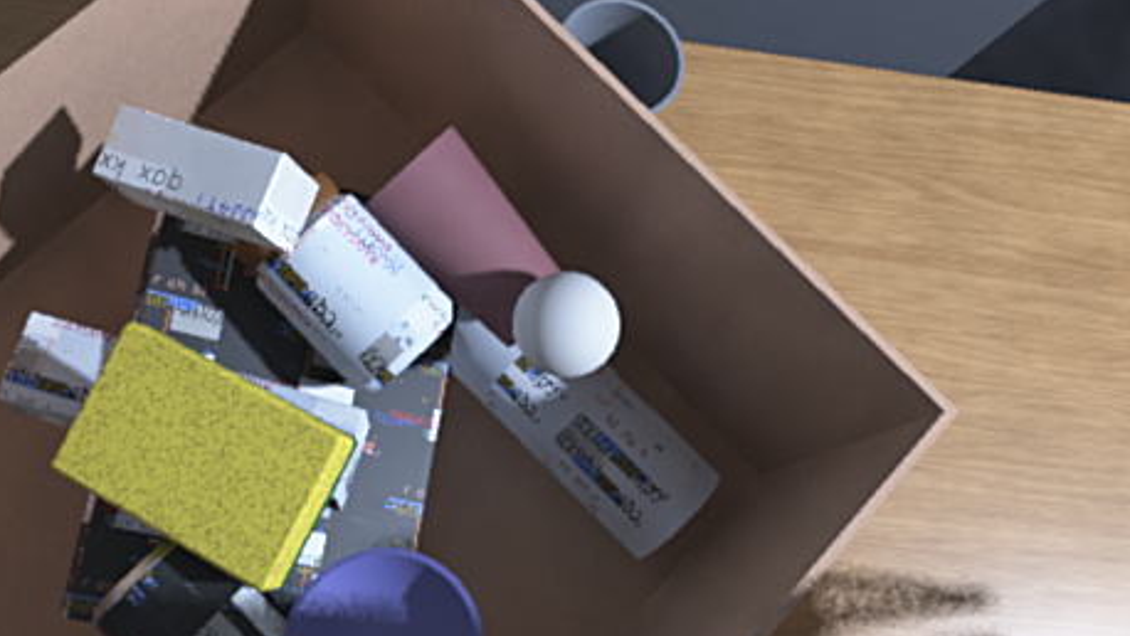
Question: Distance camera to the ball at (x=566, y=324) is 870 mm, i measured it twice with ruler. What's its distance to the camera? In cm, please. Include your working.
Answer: Depth = 87.0 cm (your figure)
So the depth is 87.0 cm.
